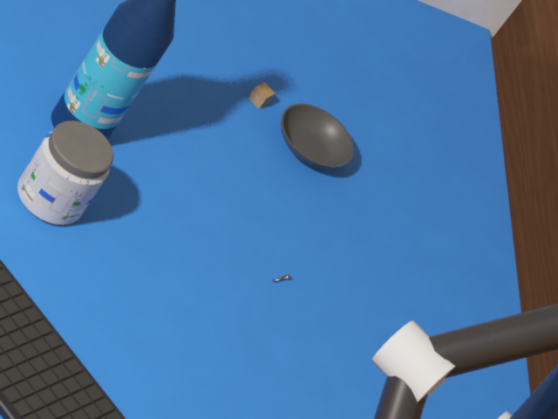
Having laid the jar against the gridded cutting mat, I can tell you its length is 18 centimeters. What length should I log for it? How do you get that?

Actual size = 18.0 cm (your figure)
Answer: 18.0 cm
